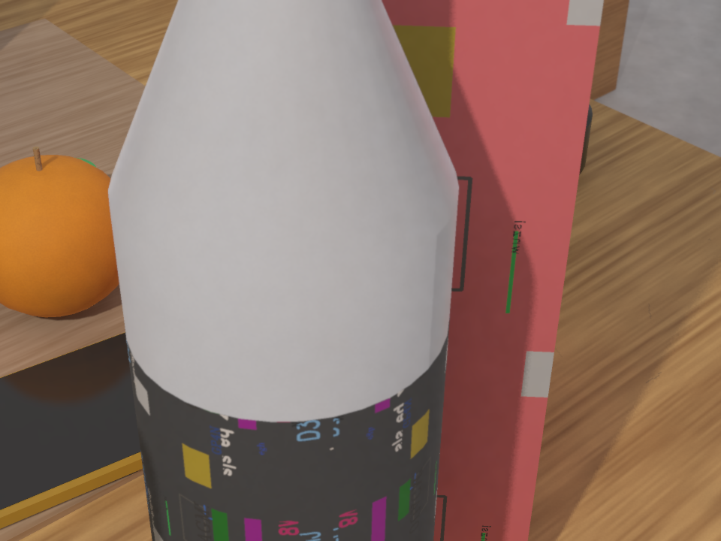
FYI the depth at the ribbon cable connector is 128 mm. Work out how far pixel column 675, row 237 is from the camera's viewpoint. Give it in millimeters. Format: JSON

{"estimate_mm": 579}

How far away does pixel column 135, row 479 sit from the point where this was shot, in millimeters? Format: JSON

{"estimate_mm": 444}

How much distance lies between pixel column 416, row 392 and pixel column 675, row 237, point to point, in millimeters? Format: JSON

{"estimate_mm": 346}

